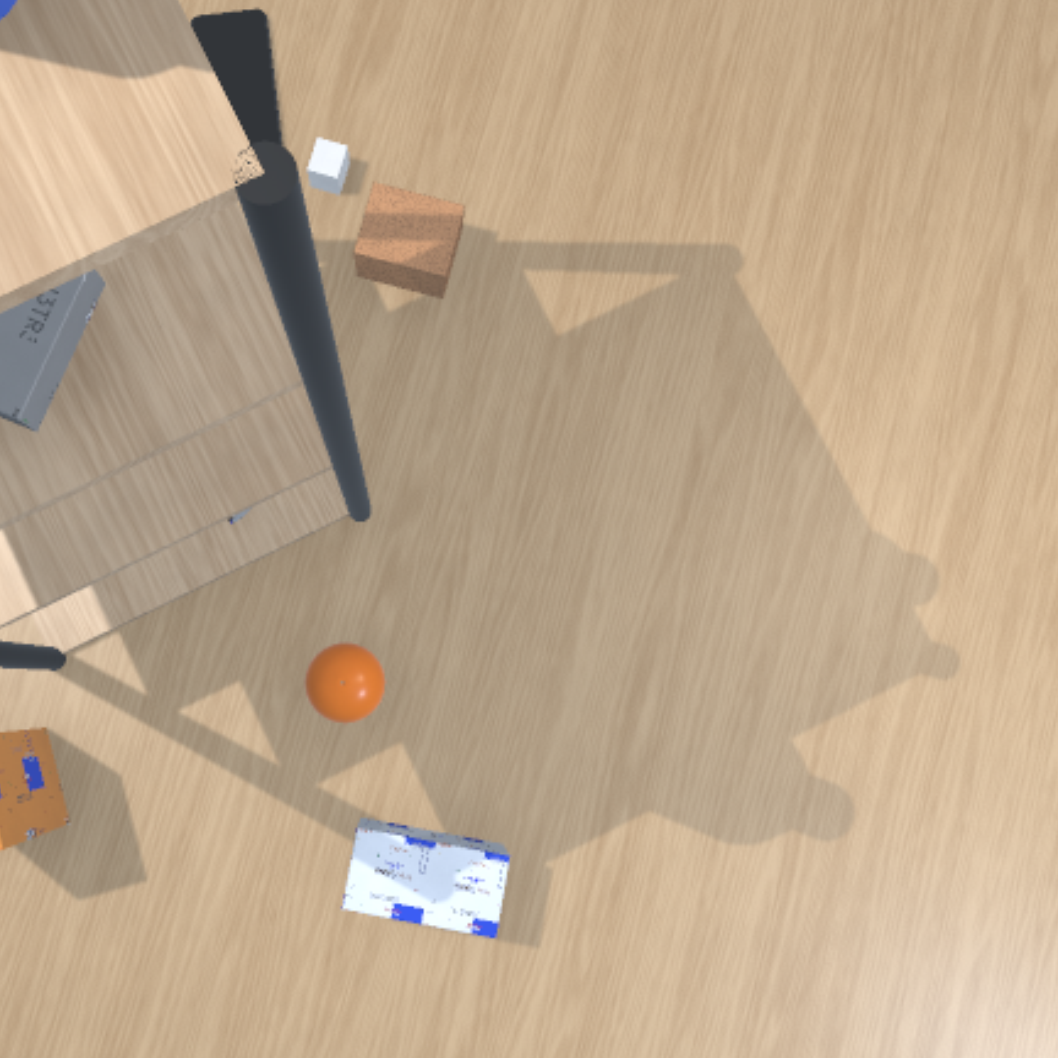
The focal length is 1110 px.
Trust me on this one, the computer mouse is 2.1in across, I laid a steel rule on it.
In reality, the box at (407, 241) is 3.5in wide.
